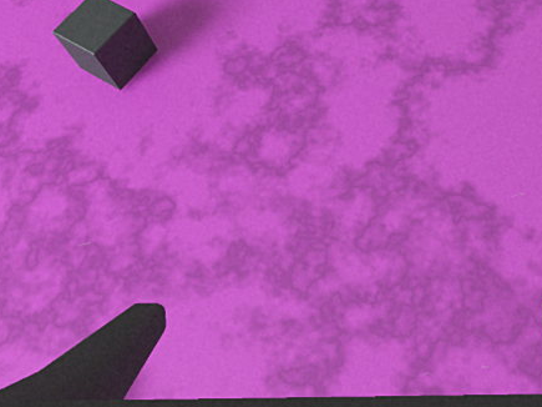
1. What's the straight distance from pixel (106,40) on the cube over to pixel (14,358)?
Around 133 mm
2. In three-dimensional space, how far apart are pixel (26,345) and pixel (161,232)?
Around 64 mm
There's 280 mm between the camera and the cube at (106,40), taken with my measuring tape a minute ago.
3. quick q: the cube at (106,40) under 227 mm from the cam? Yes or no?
No
